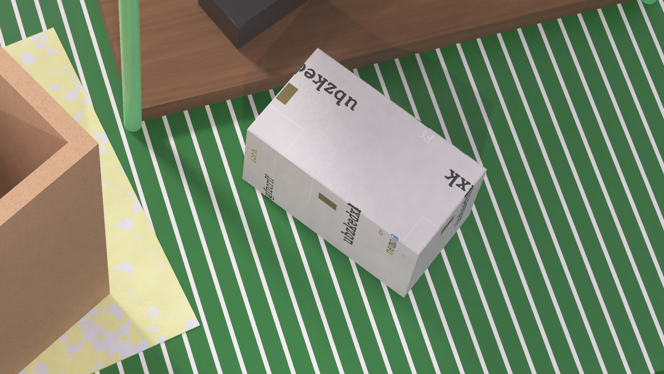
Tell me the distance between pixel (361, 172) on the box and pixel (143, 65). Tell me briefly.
Roughly 163 mm.

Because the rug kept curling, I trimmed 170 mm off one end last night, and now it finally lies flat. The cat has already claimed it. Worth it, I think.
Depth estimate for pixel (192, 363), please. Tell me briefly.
Around 1138 mm.

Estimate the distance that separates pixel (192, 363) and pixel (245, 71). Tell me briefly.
Close to 180 mm.

